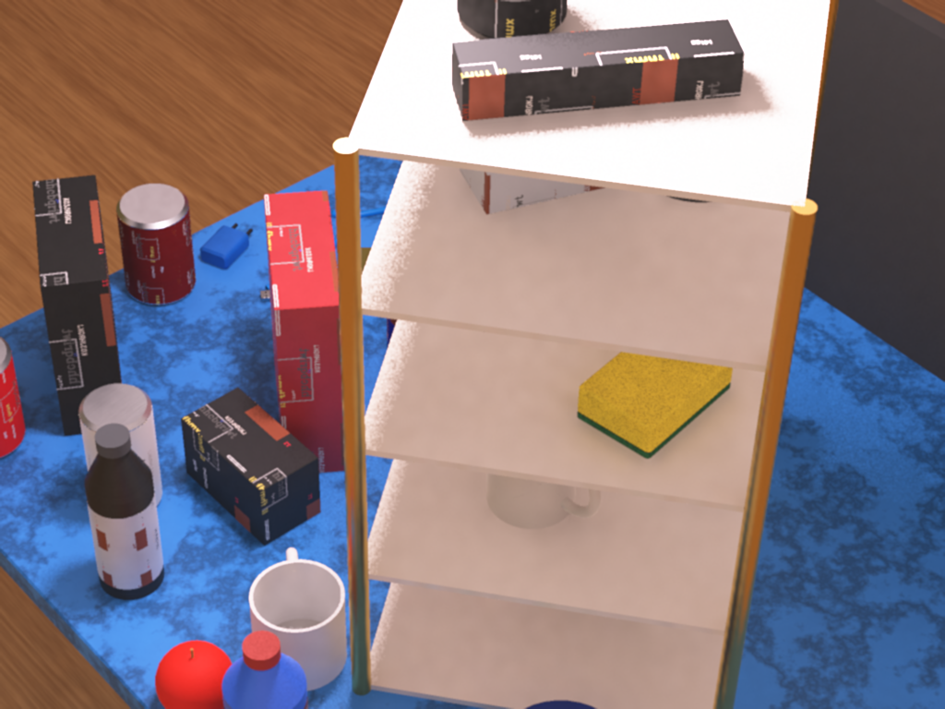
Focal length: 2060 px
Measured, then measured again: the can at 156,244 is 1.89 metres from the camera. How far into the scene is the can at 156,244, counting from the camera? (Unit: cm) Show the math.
Depth = 189.0 cm (given)
Answer: 189.0 cm
